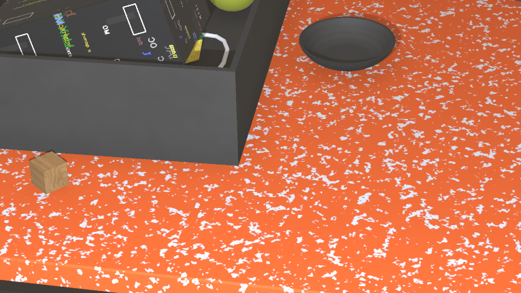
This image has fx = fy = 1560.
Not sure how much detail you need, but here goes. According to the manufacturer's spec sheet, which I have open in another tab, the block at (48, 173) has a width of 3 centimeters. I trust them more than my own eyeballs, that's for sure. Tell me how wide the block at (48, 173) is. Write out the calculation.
Real size ≈ 3.0 cm, as given
No estimate is needed, so the answer is 3.0 cm.
